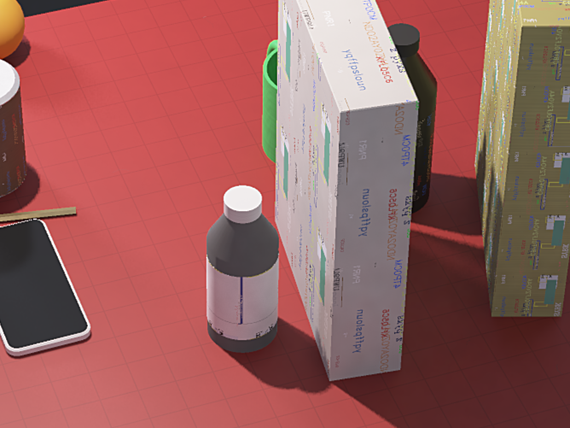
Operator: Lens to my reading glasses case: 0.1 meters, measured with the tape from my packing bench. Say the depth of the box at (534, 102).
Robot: 1.81 meters
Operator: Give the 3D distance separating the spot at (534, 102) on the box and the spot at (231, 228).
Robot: 0.26 meters
